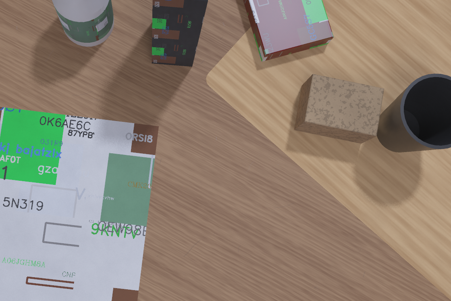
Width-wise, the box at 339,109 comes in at 7.8 cm.
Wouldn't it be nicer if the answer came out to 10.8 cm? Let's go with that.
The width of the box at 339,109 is 7.8 cm.
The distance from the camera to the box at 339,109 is 70.7 cm.
